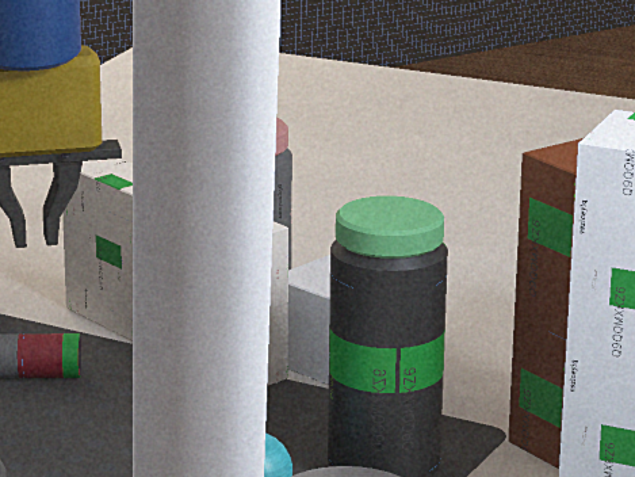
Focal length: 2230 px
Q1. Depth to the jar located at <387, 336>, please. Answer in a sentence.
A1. It's roughly 1.143 m from the lens.

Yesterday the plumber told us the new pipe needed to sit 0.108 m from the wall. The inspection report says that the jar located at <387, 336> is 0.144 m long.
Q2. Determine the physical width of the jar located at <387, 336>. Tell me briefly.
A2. 0.06 m wide.

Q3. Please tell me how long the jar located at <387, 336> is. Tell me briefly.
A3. 0.144 m end to end.

